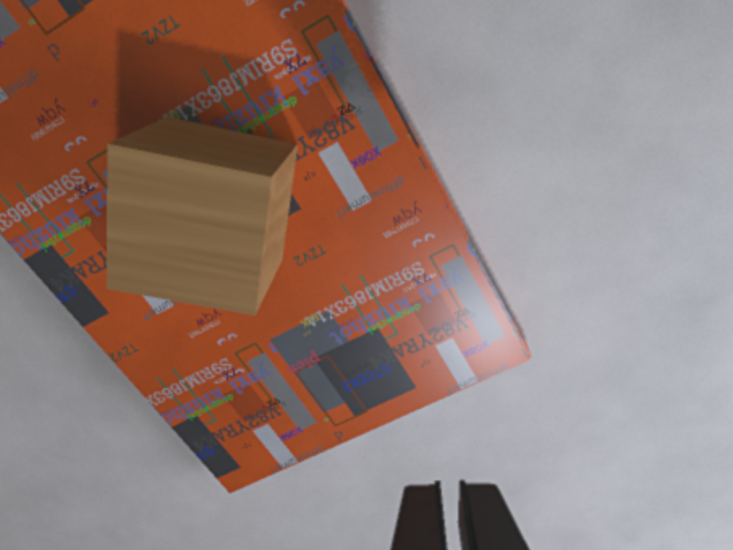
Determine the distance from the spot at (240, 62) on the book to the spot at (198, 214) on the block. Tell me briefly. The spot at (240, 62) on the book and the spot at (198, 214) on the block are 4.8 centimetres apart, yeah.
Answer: Straight line: 4.8 centimetres.
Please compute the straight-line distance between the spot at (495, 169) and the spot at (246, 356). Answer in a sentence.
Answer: It comes to 10.2 centimetres.
